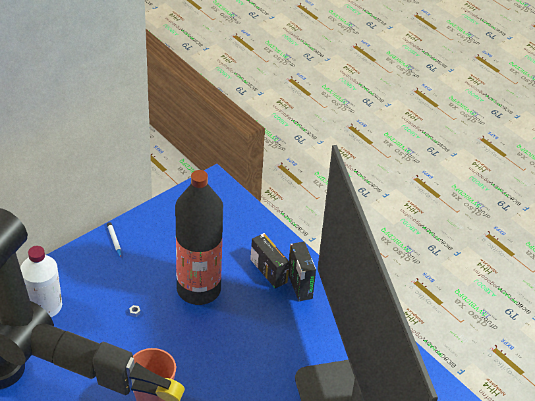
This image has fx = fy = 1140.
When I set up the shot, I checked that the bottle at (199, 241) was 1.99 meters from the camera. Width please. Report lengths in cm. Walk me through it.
Distance = 199.0 cm (from the question)
Opposite edges: (176, 237), (222, 237)
Size in pixels = 222 - 176 = 46 px
Real size = distance * size in pixels / focal length = 199.0 * 46 / 1140 = 8.0 cm
